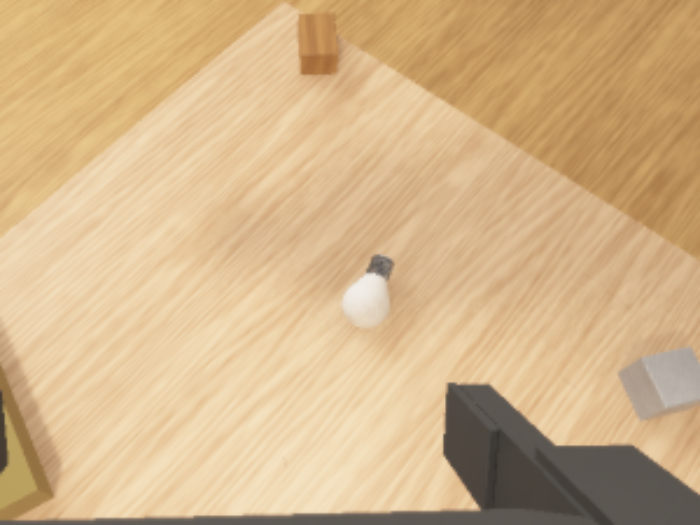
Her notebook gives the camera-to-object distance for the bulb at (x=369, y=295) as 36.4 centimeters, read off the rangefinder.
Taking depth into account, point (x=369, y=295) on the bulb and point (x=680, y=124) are 127.5 centimeters apart.
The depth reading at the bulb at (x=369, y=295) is 36.4 centimeters.
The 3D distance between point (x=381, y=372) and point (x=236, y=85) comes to 22.4 centimeters.
